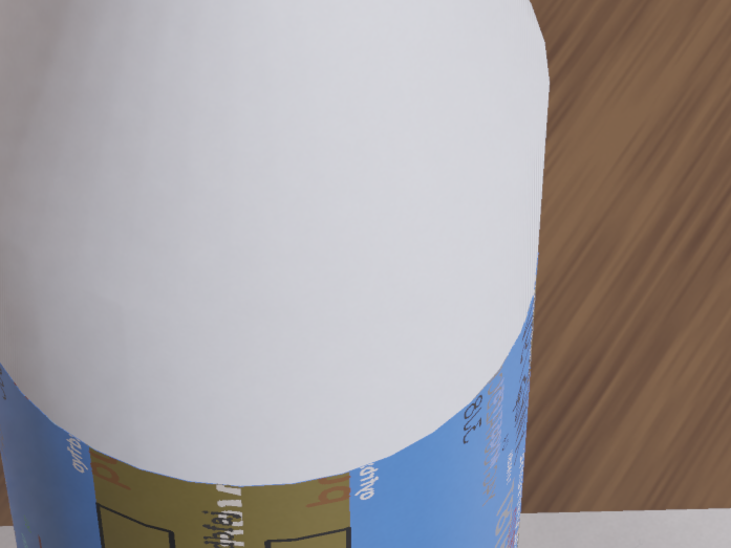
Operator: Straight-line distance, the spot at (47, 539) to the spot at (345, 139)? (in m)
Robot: About 0.1 metres.
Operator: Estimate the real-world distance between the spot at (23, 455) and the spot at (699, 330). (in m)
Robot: About 0.206 metres.
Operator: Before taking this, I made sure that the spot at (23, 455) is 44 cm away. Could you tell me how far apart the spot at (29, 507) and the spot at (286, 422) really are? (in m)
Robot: About 0.062 metres.
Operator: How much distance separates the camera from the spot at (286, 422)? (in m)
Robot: About 0.404 metres.
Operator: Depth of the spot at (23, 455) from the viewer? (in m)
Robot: 0.44 metres.
